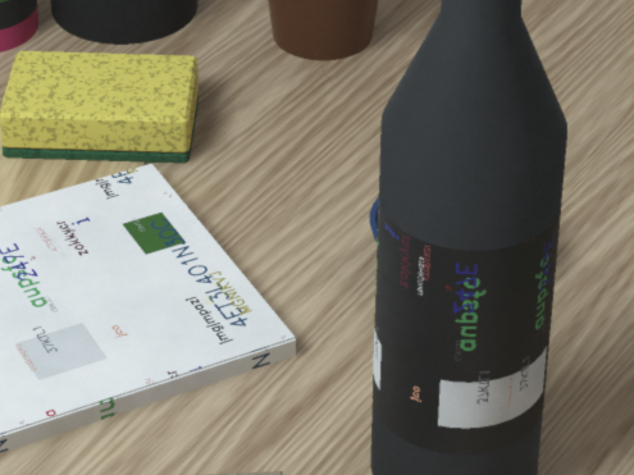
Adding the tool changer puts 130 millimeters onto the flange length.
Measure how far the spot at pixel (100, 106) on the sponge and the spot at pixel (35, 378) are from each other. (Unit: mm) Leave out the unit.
206
